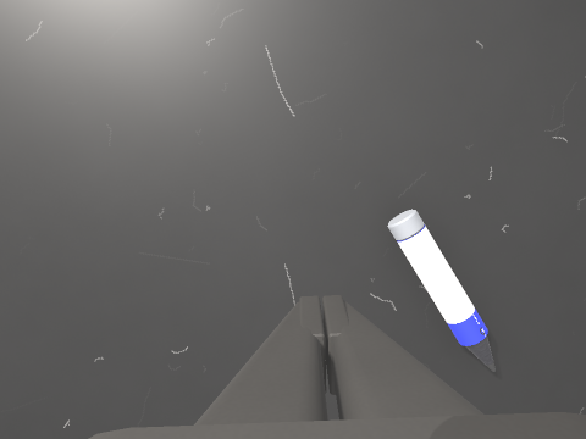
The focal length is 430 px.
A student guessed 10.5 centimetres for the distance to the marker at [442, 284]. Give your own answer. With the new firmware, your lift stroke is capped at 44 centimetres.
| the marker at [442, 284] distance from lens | 20.5 centimetres |
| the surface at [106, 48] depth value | 20.9 centimetres |
